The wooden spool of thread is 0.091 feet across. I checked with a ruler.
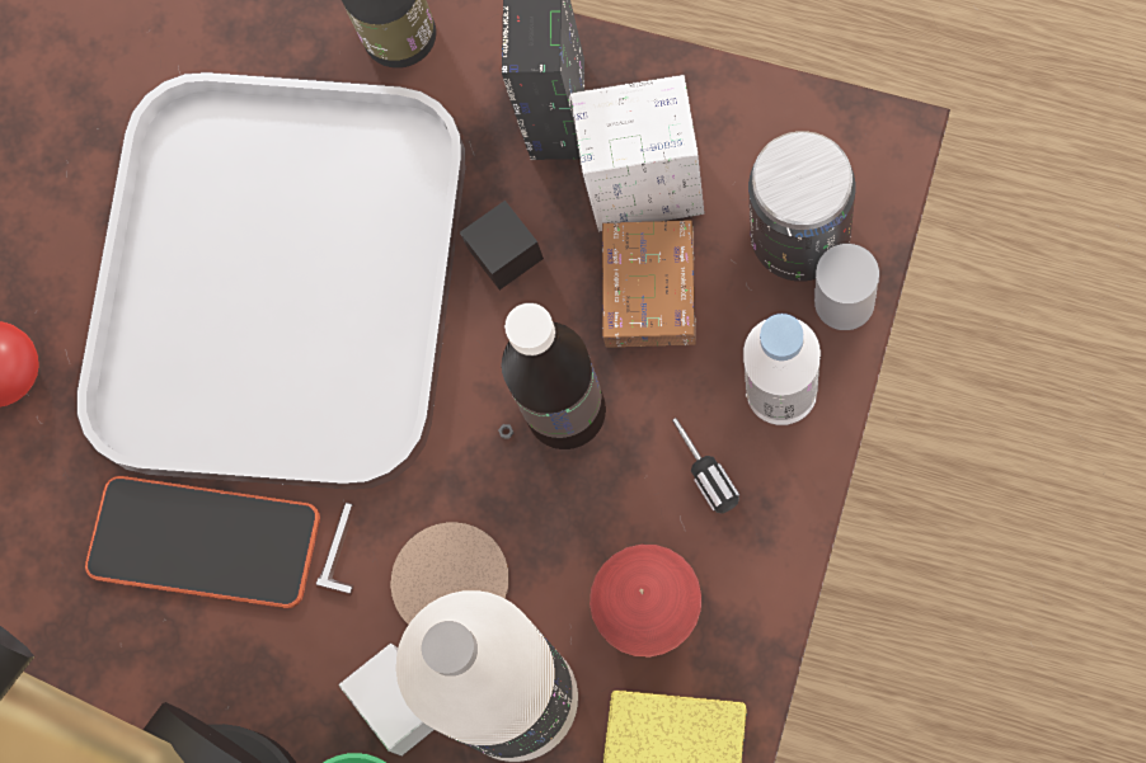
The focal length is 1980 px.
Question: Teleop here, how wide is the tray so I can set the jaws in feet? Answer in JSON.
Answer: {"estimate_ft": 0.9}

